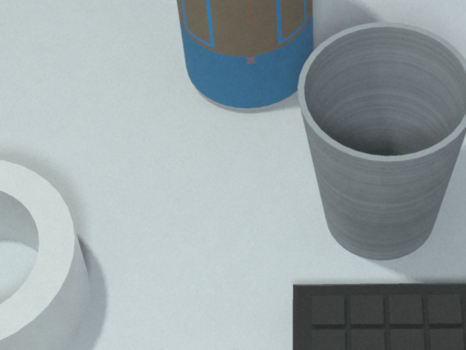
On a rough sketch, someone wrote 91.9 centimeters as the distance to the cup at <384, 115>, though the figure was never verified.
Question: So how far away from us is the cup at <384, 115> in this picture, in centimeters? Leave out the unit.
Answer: 67.3

